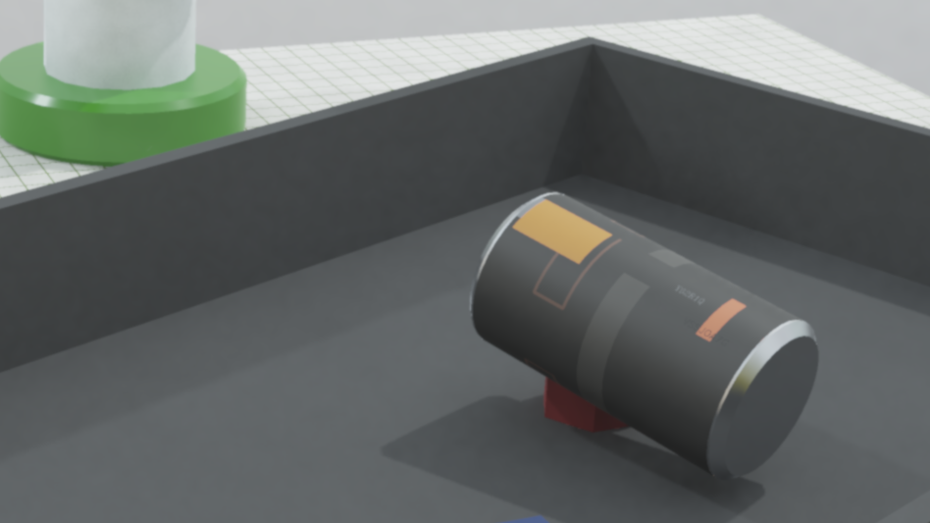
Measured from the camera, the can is 79.1 centimetres away.
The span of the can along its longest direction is 13.3 centimetres.
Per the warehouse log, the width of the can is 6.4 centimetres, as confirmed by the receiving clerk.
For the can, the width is 6.4 centimetres.
